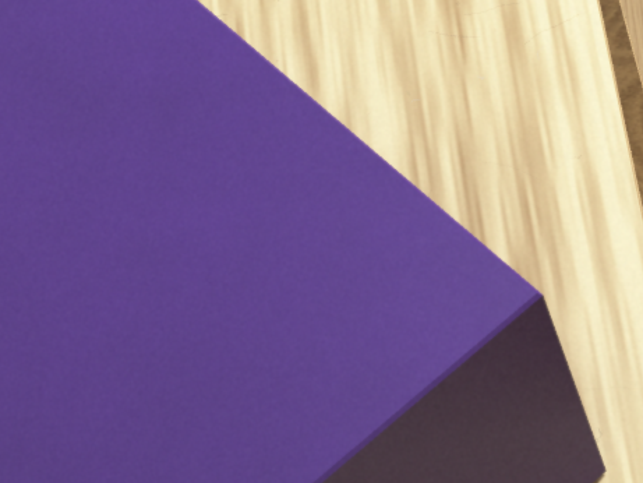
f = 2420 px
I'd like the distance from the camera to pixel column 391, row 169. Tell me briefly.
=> The depth is 50.3 centimetres.
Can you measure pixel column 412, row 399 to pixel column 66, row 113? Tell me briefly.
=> Approximately 11.7 centimetres.
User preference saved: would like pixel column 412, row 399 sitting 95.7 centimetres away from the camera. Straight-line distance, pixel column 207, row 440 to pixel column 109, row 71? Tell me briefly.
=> Estimated: 10.3 centimetres.
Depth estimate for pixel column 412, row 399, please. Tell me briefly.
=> Approximately 46.9 centimetres.
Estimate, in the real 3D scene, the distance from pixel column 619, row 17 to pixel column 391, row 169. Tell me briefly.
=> 32.3 centimetres or so.
